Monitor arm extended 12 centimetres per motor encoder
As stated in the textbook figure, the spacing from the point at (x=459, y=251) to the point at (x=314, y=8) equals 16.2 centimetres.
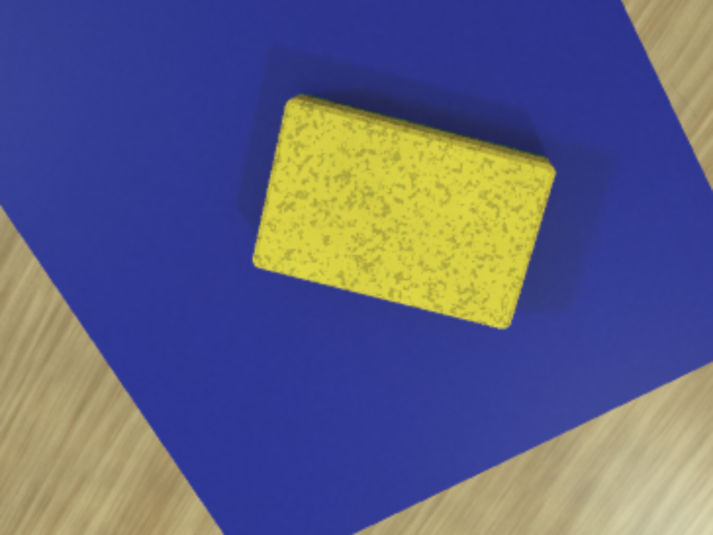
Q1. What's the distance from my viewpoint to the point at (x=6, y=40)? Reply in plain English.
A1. That's 53.3 centimetres.

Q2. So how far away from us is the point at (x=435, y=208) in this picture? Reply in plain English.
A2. The camera is 50 centimetres from the point at (x=435, y=208).

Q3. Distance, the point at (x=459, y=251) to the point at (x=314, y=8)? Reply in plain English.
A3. From what you told me, 16.2 centimetres.

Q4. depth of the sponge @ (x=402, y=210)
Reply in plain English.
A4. 50.2 centimetres from the camera.

